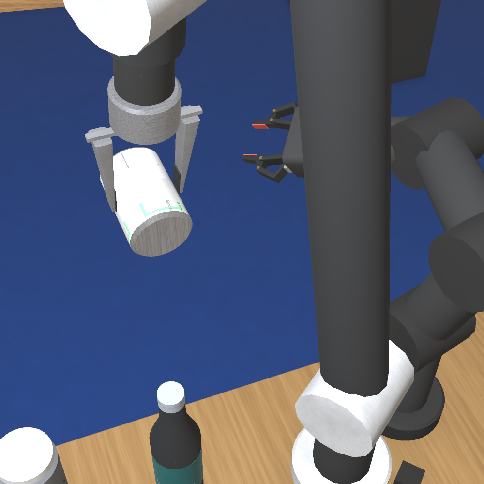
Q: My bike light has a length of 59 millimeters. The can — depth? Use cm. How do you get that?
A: Physical size ≈ 12.7 cm
Endpoints: (120, 151), (170, 251)
Size in the image = √((170 - 120)² + (251 - 151)²) = 112 px
Focal length ≈ 810 px
Depth = focal length · physical size / size in the image = 810 · 12.7 / 112 = 91.8 cm
